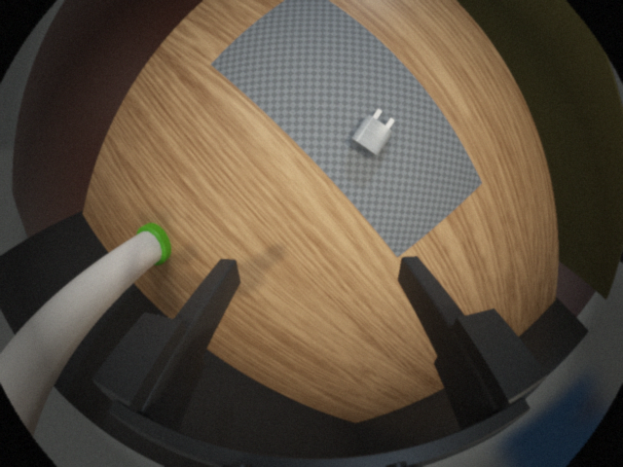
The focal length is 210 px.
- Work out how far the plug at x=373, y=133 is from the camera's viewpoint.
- That's 25.9 cm.
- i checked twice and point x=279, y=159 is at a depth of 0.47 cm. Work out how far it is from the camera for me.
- About 30.5 cm, going by the photo. Is 0.47 cm a typo?
